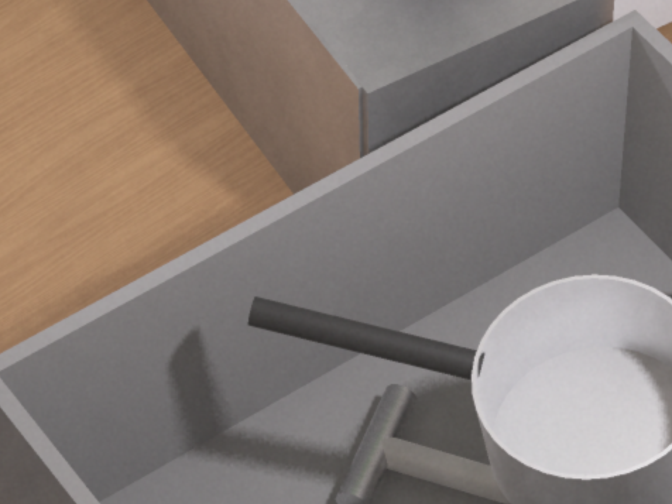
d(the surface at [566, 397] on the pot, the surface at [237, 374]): 0.26 m
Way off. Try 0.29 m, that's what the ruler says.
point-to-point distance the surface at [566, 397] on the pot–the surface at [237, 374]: 0.29 m
